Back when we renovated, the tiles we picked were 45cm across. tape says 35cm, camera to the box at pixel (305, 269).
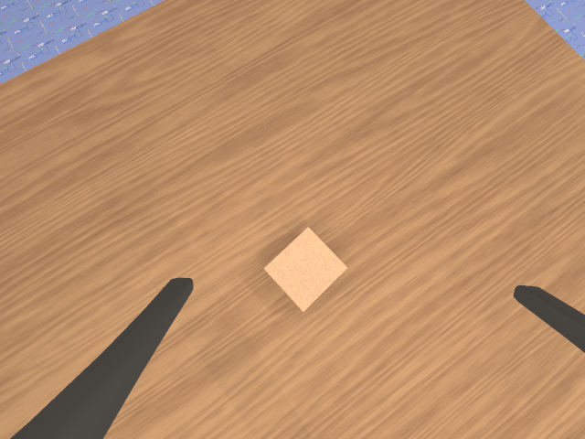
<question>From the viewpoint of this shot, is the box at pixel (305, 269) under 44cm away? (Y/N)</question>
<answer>Y</answer>
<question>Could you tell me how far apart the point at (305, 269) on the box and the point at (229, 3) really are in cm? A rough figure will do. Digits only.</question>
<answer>46</answer>
